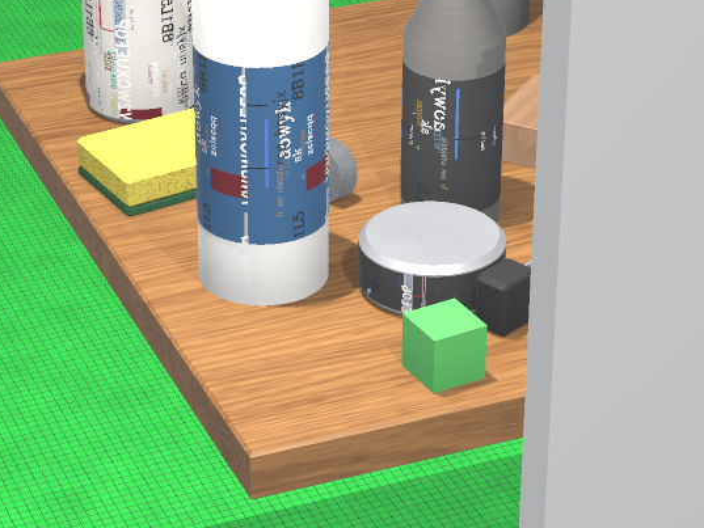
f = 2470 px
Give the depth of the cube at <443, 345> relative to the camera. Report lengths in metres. 1.32 m
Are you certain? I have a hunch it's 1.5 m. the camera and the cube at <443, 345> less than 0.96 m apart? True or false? false
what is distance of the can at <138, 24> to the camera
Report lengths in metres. 1.58 m
